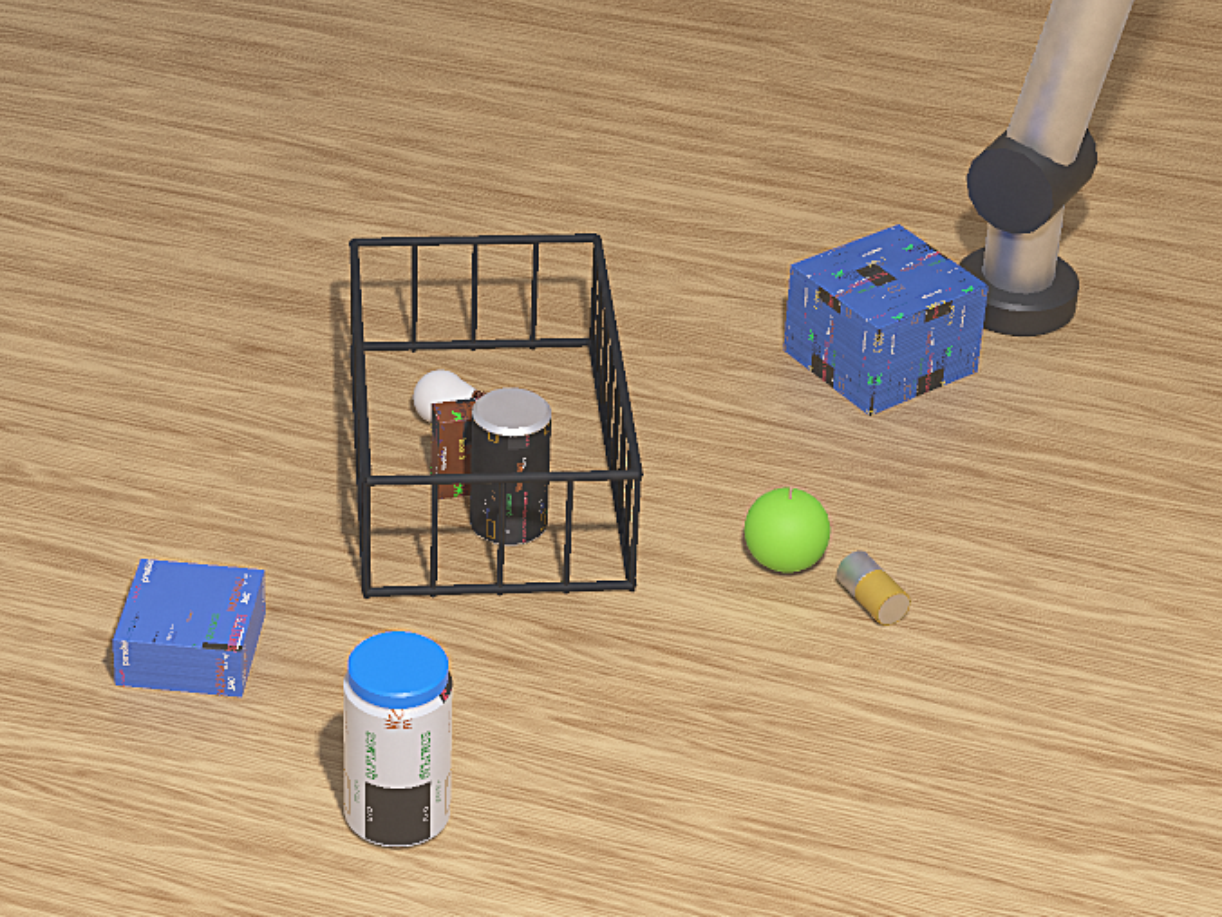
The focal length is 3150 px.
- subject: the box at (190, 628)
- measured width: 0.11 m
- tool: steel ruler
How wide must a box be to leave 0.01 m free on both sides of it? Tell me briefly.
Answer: It works out to 0.13 m.
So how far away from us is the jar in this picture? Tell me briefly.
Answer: Measured from the camera, the jar is 2.29 m away.
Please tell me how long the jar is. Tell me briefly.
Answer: The true length of the jar, not its pixel size, is 0.16 m.
